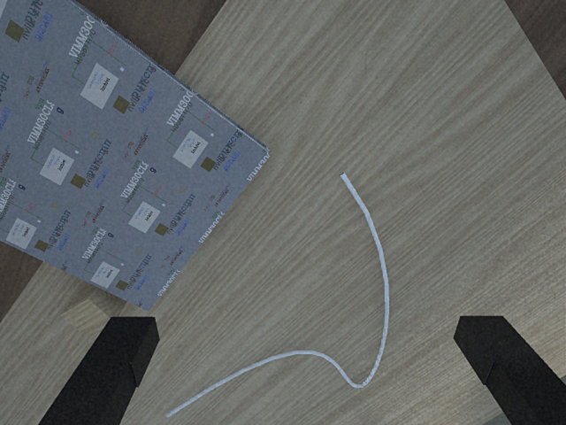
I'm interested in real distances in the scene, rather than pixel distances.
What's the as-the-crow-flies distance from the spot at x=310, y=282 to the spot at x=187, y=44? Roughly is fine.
0.17 m.
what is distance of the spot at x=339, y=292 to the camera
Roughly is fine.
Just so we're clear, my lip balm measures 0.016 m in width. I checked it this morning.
0.24 m.
